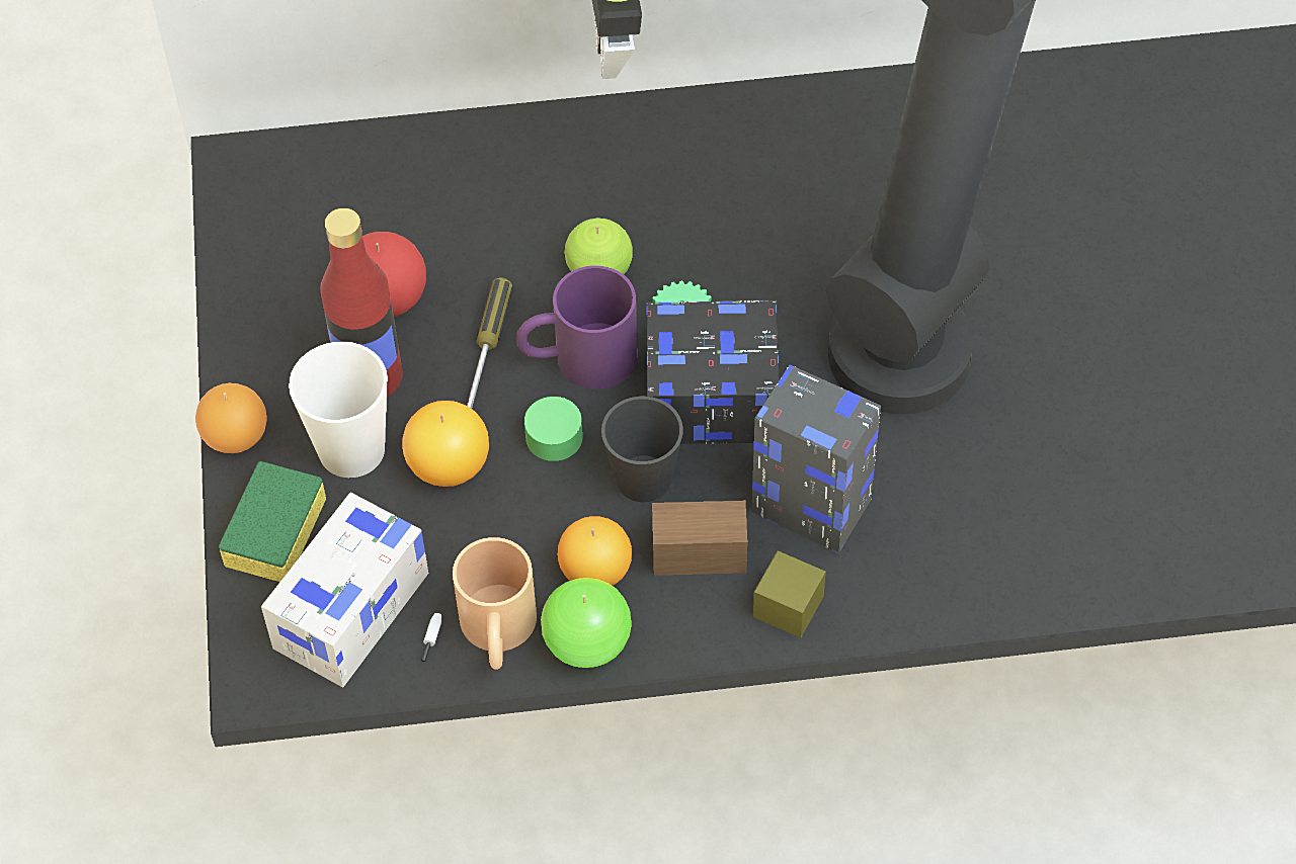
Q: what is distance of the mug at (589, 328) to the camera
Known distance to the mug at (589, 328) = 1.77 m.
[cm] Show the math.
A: Distance = 177.0 cm (as stated)
There's nothing to calculate: the depth is 177.0 cm.
